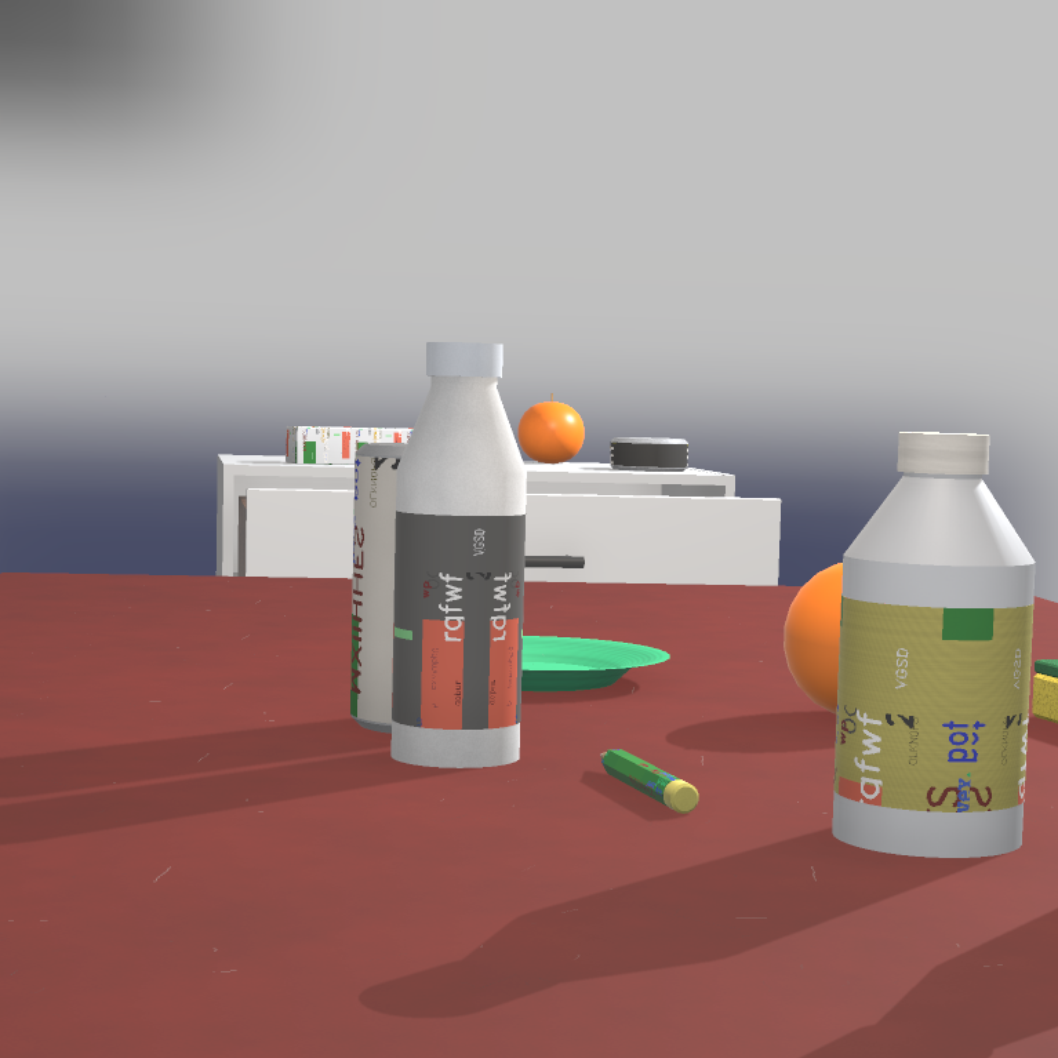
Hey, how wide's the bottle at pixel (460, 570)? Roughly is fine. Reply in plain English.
It measures about 5 centimetres.
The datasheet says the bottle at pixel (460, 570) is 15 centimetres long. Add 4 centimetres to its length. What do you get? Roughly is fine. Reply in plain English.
It works out to 19 centimetres.
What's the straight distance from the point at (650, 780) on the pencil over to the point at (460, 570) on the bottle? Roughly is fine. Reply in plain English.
11 centimetres
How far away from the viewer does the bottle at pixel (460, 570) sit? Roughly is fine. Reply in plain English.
It's 73 centimetres away.
